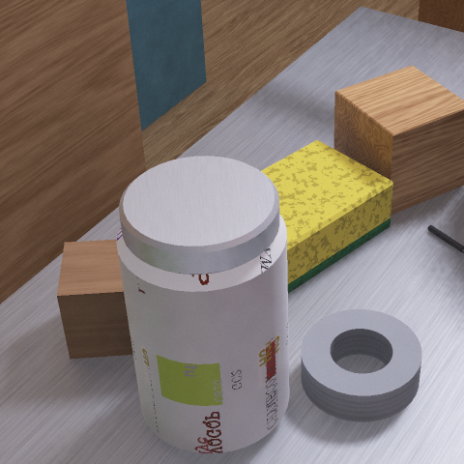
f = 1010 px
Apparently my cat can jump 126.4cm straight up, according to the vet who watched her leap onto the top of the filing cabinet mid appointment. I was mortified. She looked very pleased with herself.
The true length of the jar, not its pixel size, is 14cm.
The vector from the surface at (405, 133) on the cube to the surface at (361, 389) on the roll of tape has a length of 17.4cm.
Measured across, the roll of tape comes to 5.9cm.
